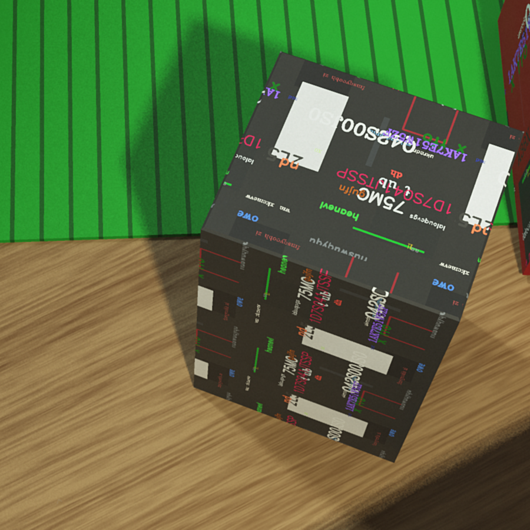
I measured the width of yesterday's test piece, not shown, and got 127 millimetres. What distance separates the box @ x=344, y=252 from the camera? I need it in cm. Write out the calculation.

True size ≈ 7.9 cm
Opposite edges: (209, 212), (466, 299)
Size in pixels = sqrt((466 - 209)^2 + (299 - 212)^2) = 271 px
Focal length ≈ 1370 px
Distance = focal length * true size / size in pixels = 1370 * 7.9 / 271 = 39.9 cm
